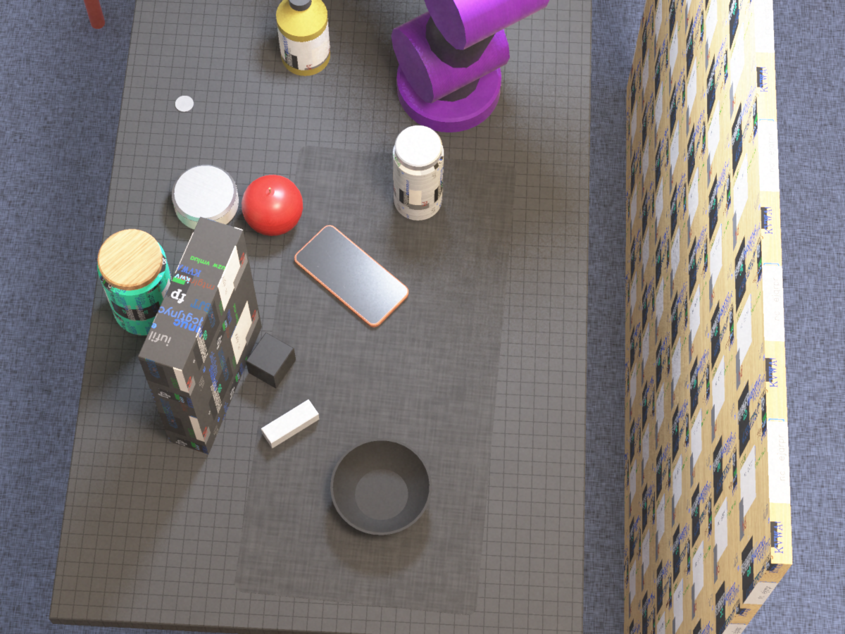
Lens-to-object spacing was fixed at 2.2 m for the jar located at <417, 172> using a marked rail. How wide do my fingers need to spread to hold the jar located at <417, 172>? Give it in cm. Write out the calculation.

Distance from the camera ≈ 220.0 cm (as stated)
Edges: (393, 172), (442, 172)
Size in the image = 442 - 393 = 49 px
Focal length ≈ 1740 px
Real size = distance from the camera × size in the image / focal length = 220.0 × 49 / 1740 = 6.2 cm
